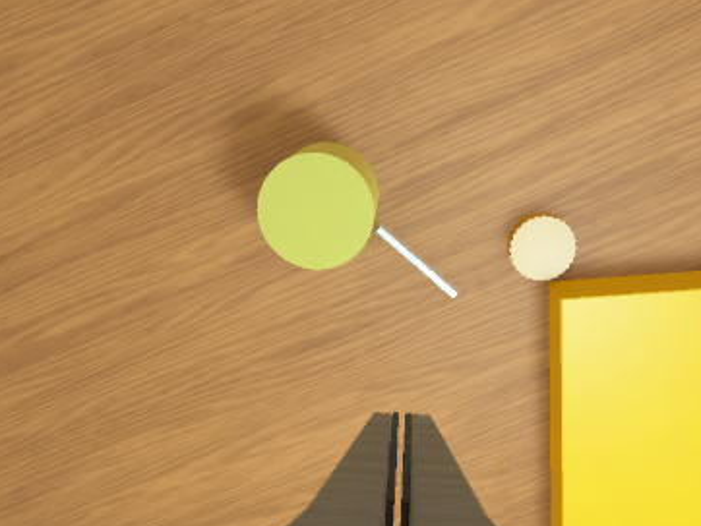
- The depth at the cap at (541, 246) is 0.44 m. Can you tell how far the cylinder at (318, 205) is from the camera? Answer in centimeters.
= 38.8
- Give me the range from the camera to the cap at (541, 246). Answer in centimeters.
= 44
